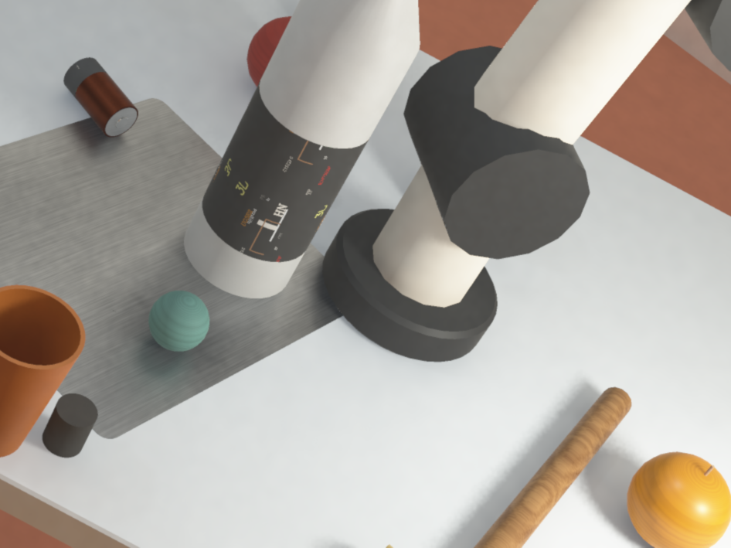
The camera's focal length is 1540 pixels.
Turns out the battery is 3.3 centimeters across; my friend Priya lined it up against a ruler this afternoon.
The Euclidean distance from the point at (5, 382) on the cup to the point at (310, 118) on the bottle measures 29.7 centimeters.
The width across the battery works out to 3.3 centimeters.
